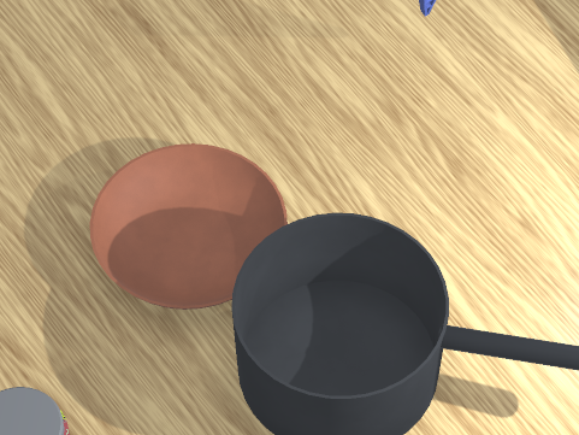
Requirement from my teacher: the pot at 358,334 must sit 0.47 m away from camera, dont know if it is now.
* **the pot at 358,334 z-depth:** 2.02 m
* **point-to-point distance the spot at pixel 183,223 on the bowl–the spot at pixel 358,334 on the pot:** 0.22 m
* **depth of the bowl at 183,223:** 2.09 m
